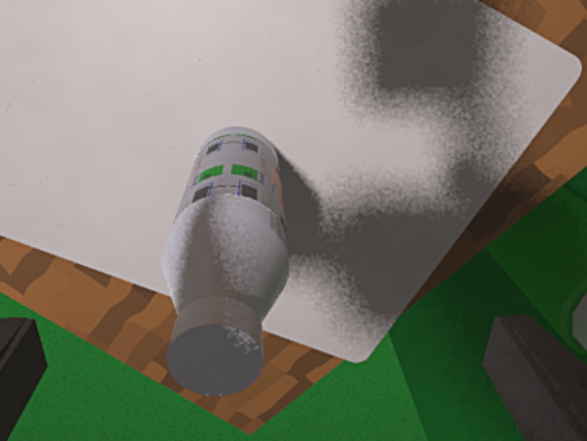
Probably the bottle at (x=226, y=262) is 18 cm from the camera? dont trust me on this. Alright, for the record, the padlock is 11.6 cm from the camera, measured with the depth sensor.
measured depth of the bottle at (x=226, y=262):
15.9 cm
